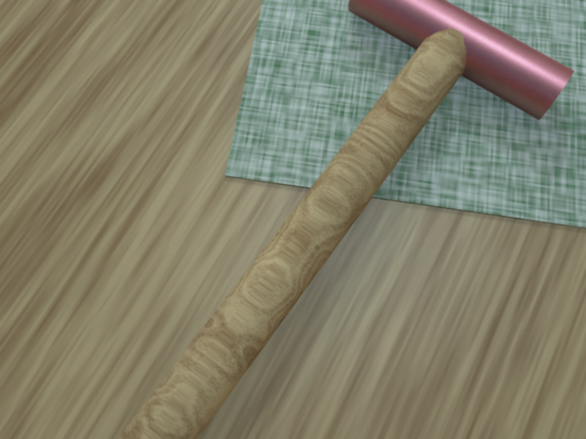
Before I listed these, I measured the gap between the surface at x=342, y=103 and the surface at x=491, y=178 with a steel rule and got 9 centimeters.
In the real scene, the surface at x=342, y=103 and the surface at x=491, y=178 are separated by 9 centimeters, point to point.
